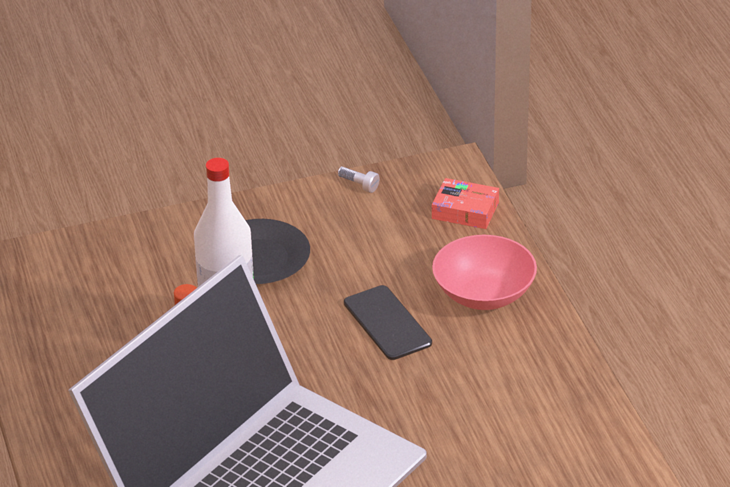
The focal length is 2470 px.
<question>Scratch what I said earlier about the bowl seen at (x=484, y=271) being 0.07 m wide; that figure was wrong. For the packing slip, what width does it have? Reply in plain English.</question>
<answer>Somewhere near 0.14 m.</answer>
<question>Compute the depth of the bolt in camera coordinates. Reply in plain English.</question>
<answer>3.67 m.</answer>
